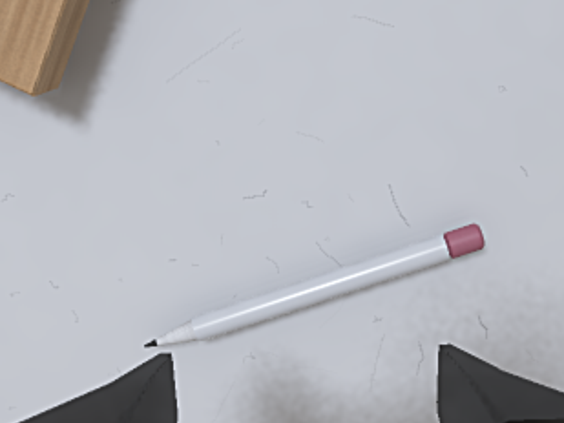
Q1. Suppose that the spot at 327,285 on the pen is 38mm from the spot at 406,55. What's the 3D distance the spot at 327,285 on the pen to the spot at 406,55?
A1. 38mm.

